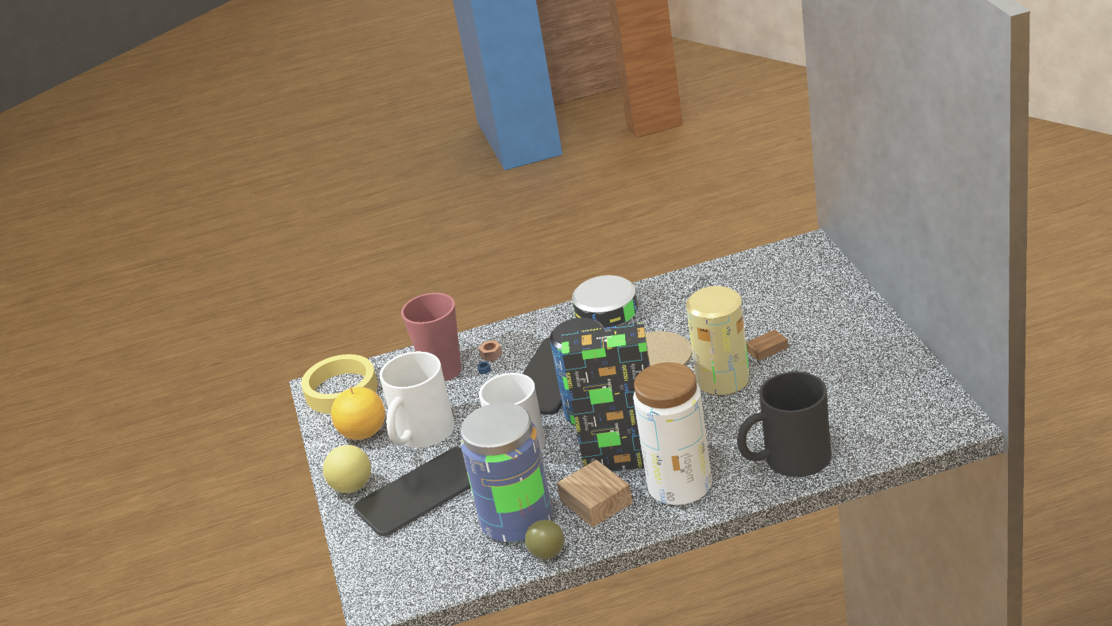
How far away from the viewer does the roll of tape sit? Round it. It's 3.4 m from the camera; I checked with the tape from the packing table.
3.4 m
